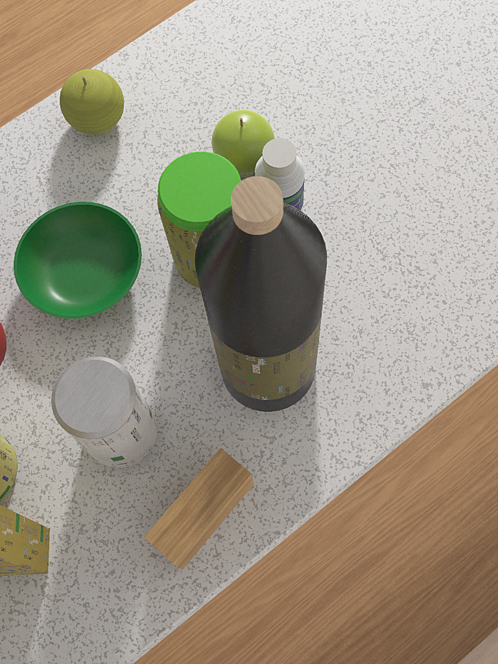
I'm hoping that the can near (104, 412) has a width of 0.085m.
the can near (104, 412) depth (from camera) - 0.637m
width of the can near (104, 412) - 0.063m
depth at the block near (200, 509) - 0.677m
